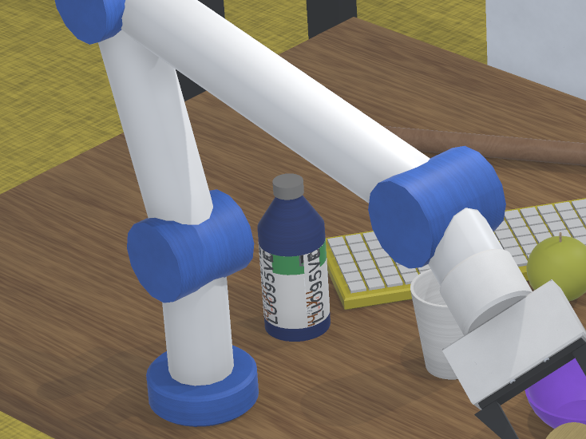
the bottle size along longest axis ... 0.17 metres.
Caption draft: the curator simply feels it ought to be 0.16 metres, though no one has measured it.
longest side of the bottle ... 0.17 metres.
